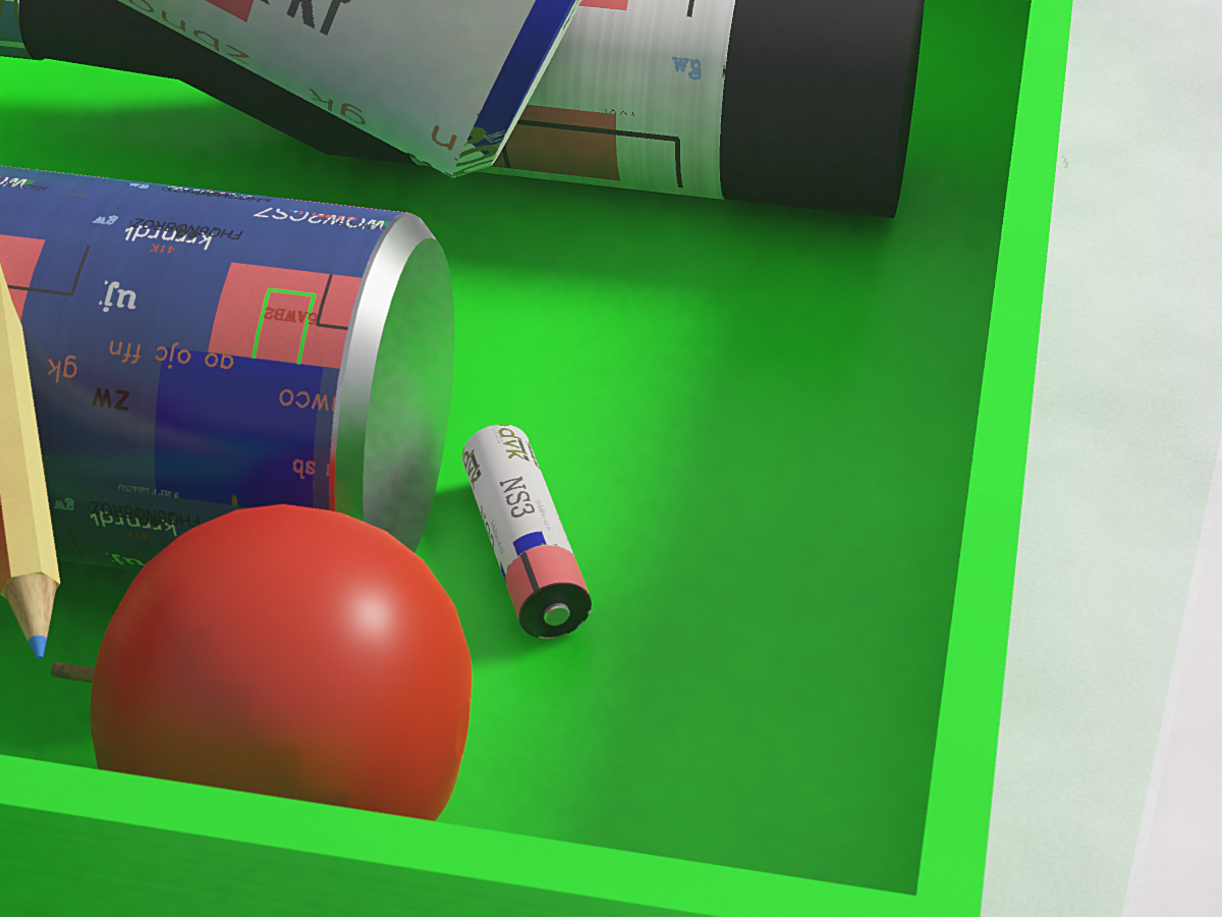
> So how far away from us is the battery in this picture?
46.1 cm
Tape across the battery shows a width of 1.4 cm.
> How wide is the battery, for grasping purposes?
1.4 cm
